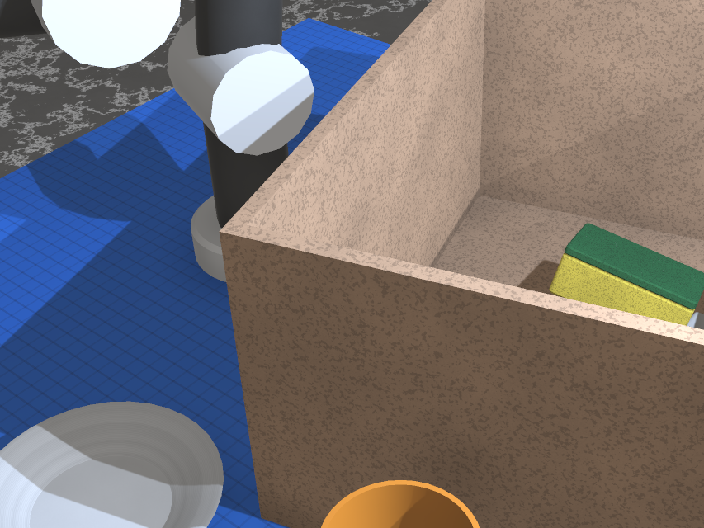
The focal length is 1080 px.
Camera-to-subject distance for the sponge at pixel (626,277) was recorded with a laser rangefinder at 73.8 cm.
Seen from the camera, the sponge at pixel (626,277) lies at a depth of 73.8 cm.
